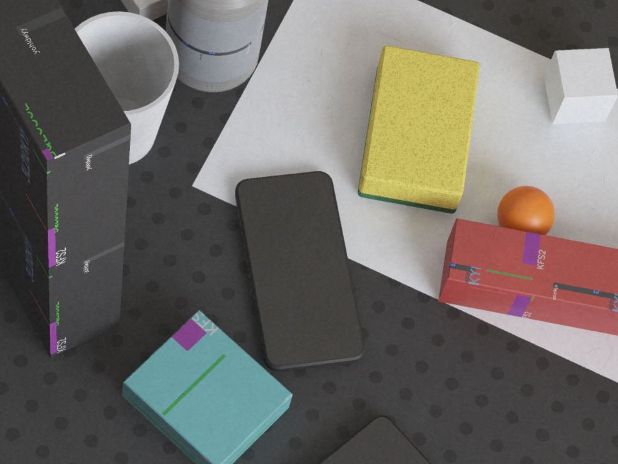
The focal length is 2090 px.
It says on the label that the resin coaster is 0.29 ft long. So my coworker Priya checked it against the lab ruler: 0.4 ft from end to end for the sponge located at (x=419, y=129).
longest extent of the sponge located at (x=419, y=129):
0.4 ft.
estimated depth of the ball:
5.1 ft.
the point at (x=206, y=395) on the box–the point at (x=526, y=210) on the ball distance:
0.9 ft.
